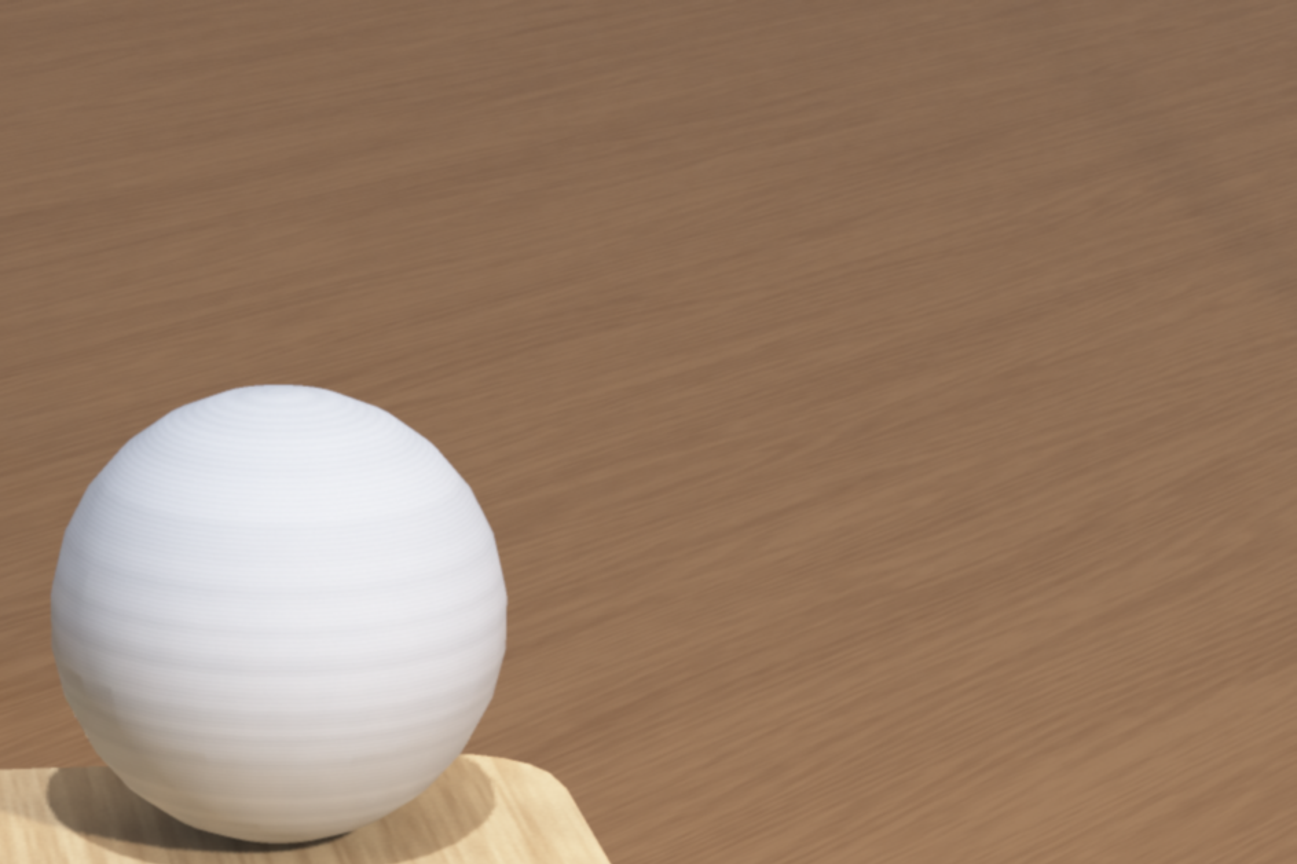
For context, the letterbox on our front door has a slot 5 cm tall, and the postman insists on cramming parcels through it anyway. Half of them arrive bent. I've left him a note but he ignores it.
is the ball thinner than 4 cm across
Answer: no
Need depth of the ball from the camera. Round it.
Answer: about 64 cm
